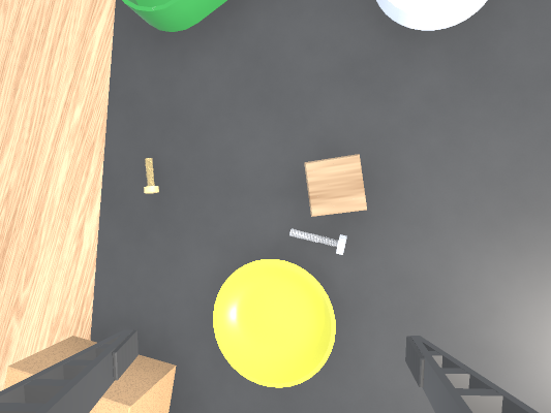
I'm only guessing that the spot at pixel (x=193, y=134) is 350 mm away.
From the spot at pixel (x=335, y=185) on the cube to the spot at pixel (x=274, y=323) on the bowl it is 121 mm.
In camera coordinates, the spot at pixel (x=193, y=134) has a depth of 269 mm.
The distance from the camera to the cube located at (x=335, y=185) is 203 mm.
